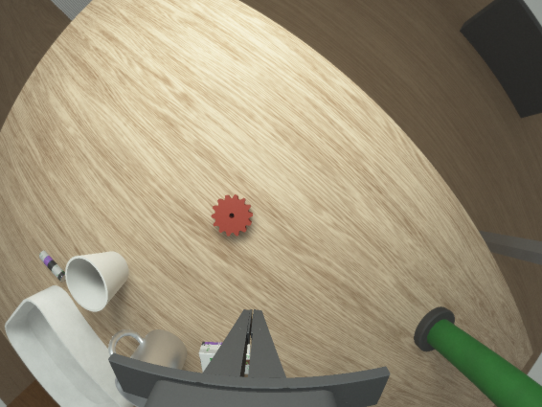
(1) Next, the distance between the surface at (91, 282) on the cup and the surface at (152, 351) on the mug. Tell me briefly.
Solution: The distance is about 131 mm.
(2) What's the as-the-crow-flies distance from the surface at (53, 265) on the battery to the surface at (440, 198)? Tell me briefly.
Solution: roughly 655 mm
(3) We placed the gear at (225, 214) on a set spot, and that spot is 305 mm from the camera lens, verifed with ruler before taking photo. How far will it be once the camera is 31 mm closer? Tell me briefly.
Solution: That comes to 274 mm.
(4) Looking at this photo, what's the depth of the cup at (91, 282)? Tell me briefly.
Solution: That's 278 mm.
